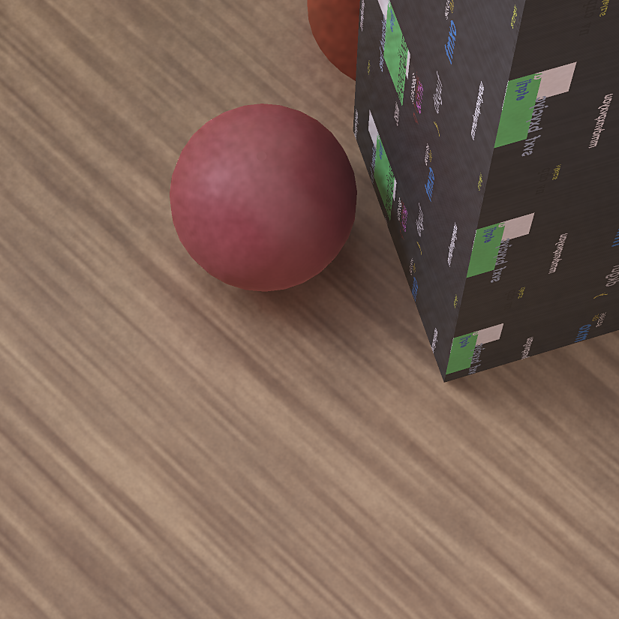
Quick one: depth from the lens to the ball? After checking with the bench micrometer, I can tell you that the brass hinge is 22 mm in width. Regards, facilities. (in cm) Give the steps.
True size: about 3.9 cm
Edge pixels: (170, 189), (356, 205)
Size in pixels = sqrt((356 - 170)^2 + (205 - 189)^2) = 187 px
Focal length: about 1860 px
Distance from the camera = focal length * true size / size in pixels = 1860 * 3.9 / 187 = 38.8 cm
